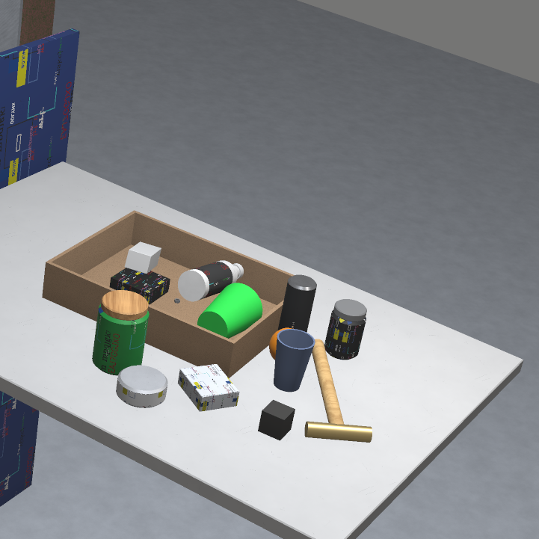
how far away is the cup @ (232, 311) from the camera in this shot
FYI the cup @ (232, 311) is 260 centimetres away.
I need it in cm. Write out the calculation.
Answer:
Distance ≈ 260.0 cm (from the question)
No estimate is needed, so the answer is 260.0 cm.
